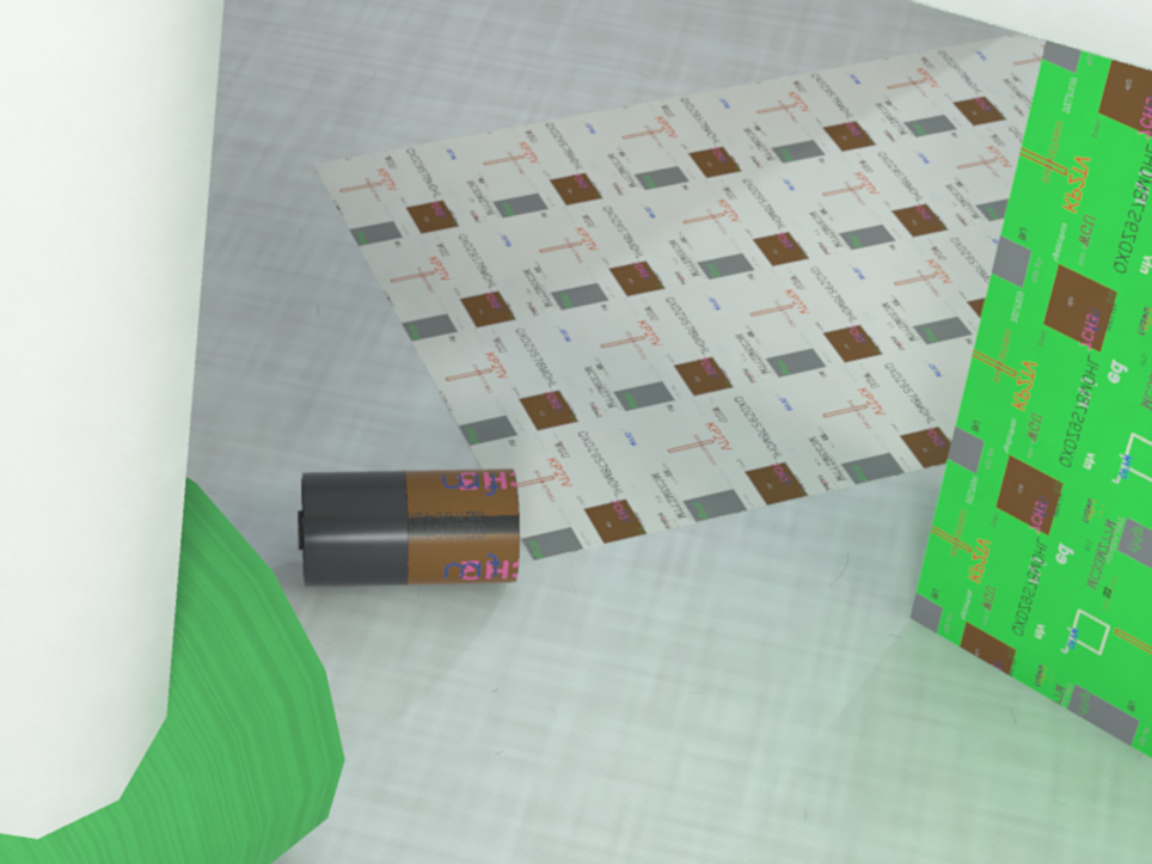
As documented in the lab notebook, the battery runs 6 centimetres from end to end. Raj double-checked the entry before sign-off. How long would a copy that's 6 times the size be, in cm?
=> 36 centimeters.
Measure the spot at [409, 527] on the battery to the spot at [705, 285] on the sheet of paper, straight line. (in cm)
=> 17.5 centimeters.
